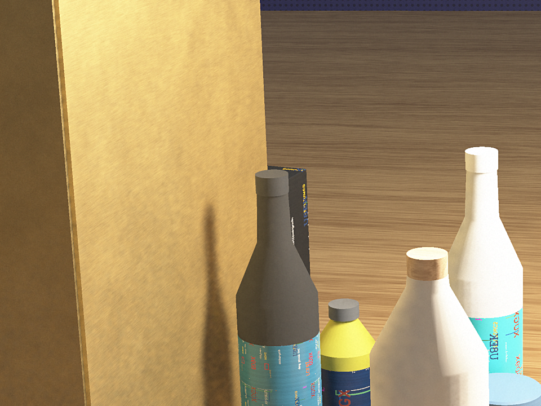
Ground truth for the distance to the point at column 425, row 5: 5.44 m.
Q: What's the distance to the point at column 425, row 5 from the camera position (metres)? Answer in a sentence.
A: Along the camera's viewing axis, the point at column 425, row 5 is 5.44 m out.
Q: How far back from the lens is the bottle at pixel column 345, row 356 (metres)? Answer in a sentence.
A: The camera depth at the bottle at pixel column 345, row 356 is 2.06 m.
